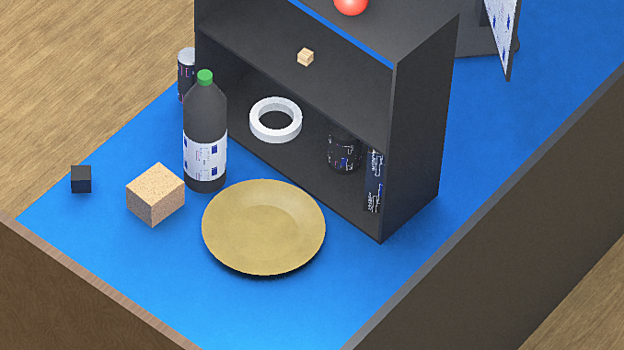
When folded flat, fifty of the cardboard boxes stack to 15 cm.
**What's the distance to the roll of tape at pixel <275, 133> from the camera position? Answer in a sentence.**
The range from the camera to the roll of tape at pixel <275, 133> is 455 cm.

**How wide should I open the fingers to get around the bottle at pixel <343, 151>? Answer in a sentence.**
The bottle at pixel <343, 151> measures 7 cm across.

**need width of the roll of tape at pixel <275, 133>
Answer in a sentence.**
The physical width of the roll of tape at pixel <275, 133> comes out to 11 cm.

